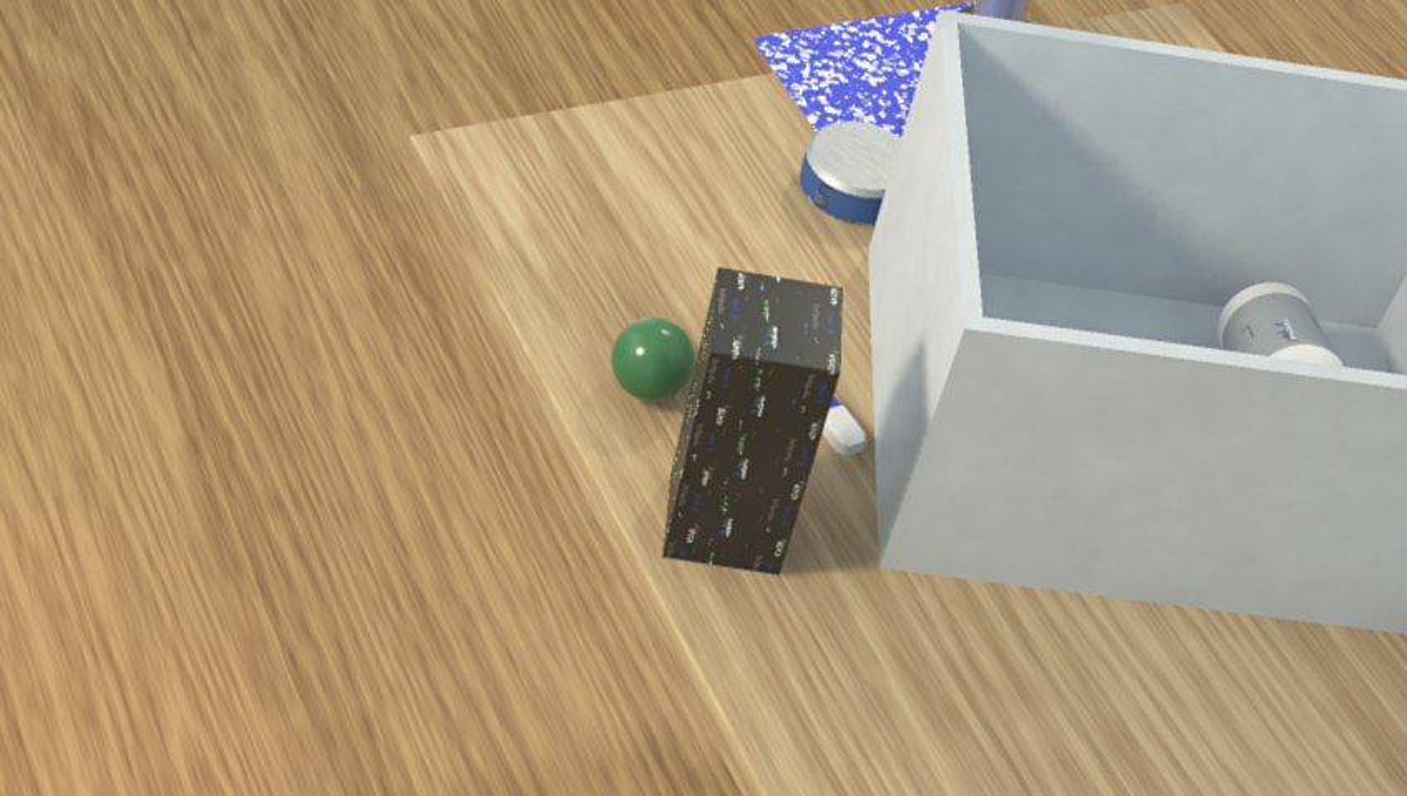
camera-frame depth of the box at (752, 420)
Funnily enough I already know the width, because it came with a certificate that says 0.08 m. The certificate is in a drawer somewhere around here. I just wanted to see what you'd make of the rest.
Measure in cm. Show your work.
Physical span = 8.0 cm (as stated)
Edges: (685, 407), (819, 437)
Span in pixels = √((819 − 685)² + (437 − 407)²) = 137 px
Focal length ≈ 2120 px
Depth = focal length × physical span / span in pixels = 2120 × 8.0 / 137 = 123.8 cm
